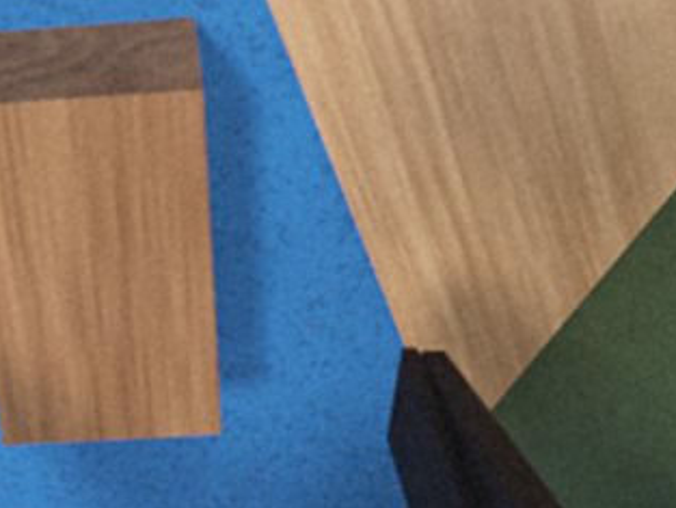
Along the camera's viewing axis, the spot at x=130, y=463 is 22.9cm out.
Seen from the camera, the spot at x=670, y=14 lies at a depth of 19.4cm.
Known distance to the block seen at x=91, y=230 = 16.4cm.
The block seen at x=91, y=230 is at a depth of 16.4cm.
